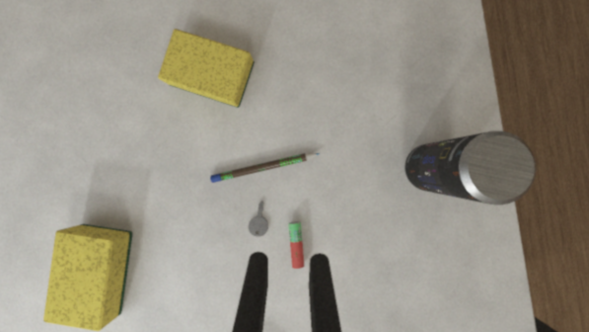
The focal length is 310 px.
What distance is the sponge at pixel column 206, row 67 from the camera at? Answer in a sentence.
The camera sees the sponge at pixel column 206, row 67 at a depth of 33.2 centimetres.
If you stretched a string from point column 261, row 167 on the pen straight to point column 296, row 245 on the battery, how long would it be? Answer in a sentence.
The vector from point column 261, row 167 on the pen to point column 296, row 245 on the battery has a length of 9.5 centimetres.
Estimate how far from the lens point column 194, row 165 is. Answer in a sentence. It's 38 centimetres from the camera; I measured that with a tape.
The z-distance from the camera to point column 194, row 165 is 38 centimetres.
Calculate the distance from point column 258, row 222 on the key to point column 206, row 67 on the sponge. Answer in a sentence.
The direct distance between point column 258, row 222 on the key and point column 206, row 67 on the sponge works out to 19 centimetres.
